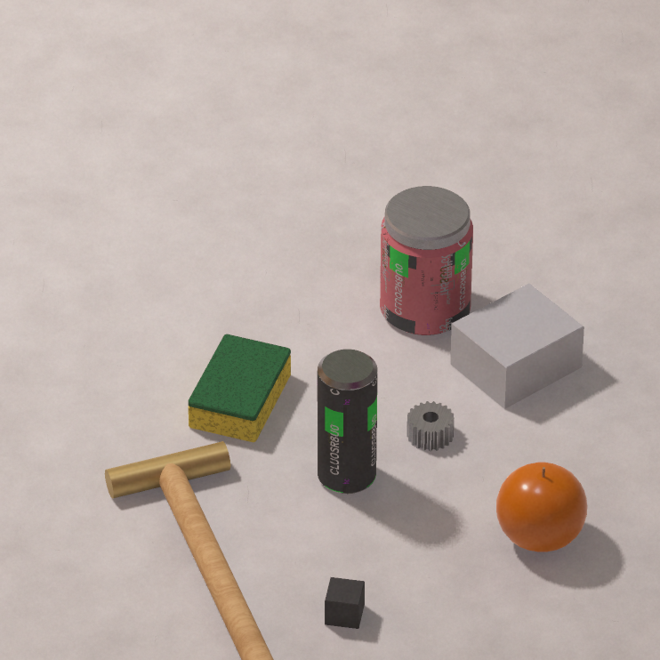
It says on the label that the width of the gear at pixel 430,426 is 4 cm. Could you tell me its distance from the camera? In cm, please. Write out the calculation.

Actual span: about 4.0 cm (given)
Edges: (407, 426), (454, 426)
Span in the image = 454 - 407 = 47 px
Focal length: about 3760 px
Distance from the camera = focal length * actual span / span in the image = 3760 * 4.0 / 47 = 320.0 cm
